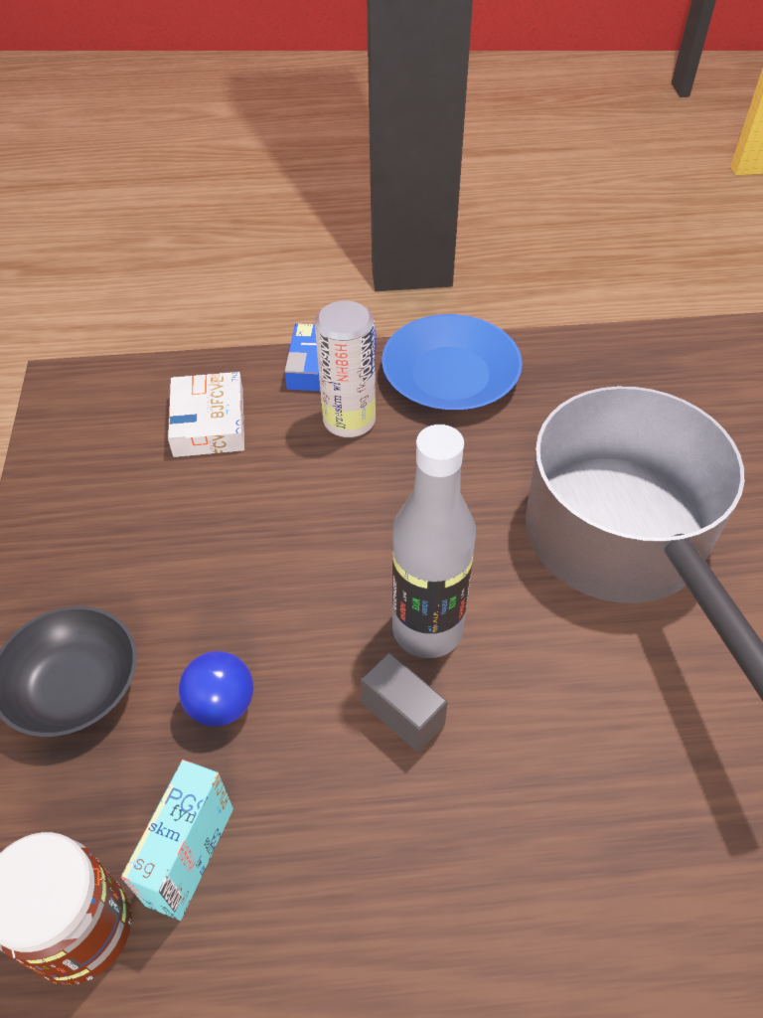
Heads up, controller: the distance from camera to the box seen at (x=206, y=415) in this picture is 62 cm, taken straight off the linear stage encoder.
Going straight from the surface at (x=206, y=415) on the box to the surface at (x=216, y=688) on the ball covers 22.5 cm.
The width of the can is 3.6 cm.
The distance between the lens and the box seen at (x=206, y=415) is 62 cm.
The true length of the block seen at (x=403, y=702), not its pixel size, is 5 cm.
